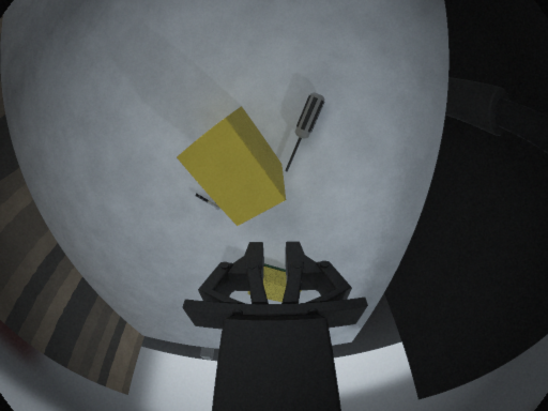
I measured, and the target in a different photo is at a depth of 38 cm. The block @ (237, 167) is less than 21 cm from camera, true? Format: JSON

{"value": true}

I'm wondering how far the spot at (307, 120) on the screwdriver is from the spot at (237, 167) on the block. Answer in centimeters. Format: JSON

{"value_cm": 10}

